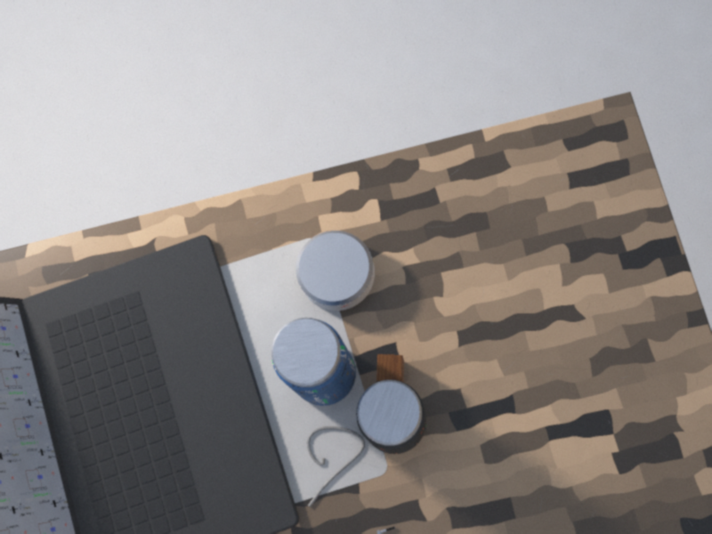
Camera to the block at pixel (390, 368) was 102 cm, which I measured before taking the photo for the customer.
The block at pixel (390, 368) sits 102 cm from the camera.
